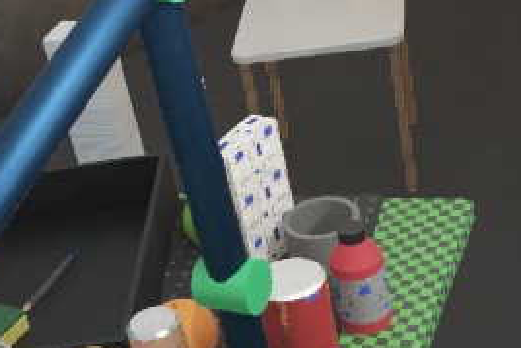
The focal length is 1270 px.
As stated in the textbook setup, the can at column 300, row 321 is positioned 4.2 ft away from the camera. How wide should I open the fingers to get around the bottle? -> 0.2 ft
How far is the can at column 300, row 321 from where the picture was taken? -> 4.2 ft
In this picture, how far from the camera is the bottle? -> 4.4 ft
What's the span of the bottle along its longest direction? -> 0.4 ft
